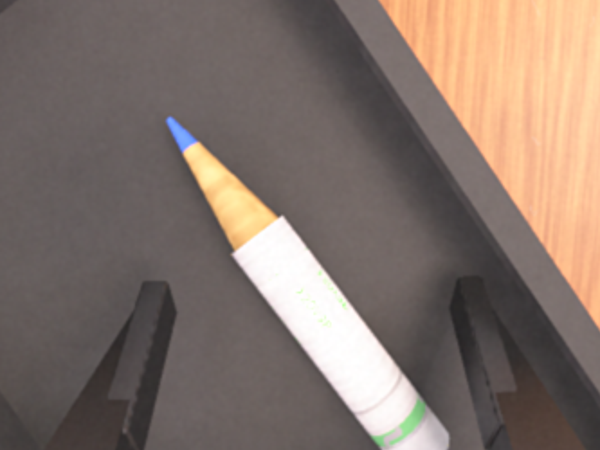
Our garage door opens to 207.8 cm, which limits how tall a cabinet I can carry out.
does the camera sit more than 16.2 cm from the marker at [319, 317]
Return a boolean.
False
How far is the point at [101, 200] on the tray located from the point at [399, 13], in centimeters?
9.8 cm
